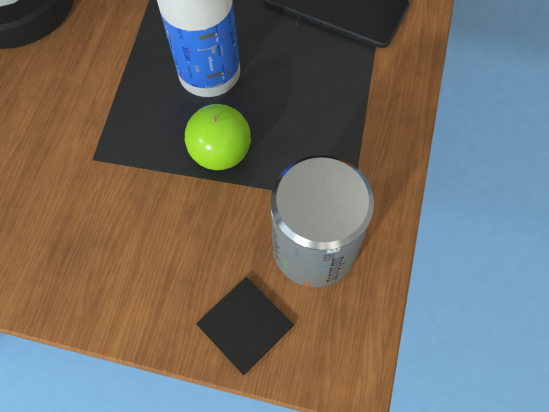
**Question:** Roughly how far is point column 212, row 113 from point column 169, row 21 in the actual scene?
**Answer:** roughly 8.5 cm

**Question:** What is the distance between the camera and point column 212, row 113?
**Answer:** roughly 47.6 cm

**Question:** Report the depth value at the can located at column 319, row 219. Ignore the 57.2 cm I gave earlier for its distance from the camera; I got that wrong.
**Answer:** roughly 38.9 cm

